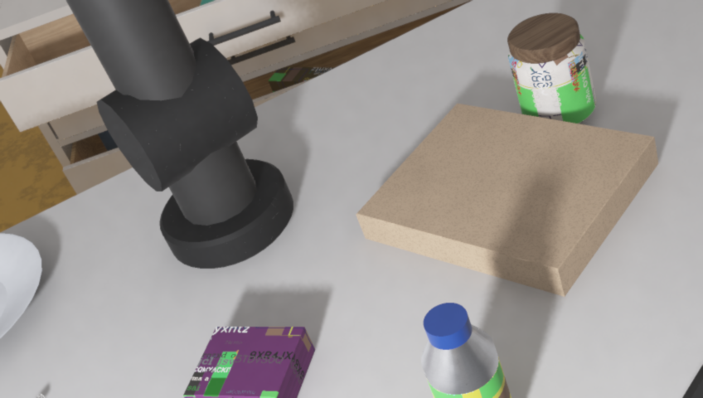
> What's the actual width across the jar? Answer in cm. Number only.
6.9
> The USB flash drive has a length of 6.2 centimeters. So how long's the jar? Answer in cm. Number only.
10
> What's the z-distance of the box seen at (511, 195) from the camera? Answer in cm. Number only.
86.7
